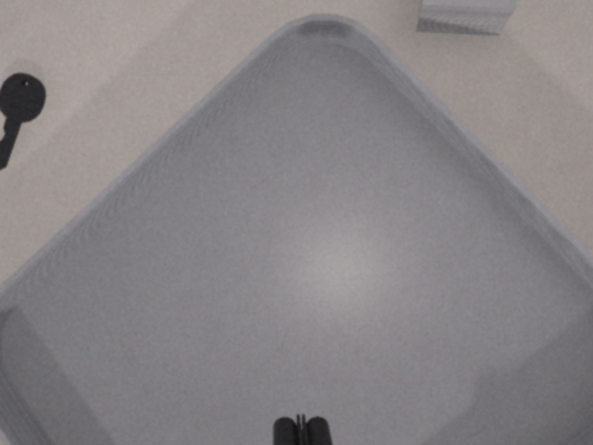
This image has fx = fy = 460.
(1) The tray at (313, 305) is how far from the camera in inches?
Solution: 8.7 inches
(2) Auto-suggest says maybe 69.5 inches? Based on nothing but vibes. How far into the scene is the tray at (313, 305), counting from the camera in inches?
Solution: 8.7 inches
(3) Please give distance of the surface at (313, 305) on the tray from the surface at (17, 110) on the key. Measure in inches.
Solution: 7.6 inches
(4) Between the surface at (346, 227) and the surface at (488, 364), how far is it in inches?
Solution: 3.5 inches
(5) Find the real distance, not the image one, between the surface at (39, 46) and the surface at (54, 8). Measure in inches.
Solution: 0.9 inches
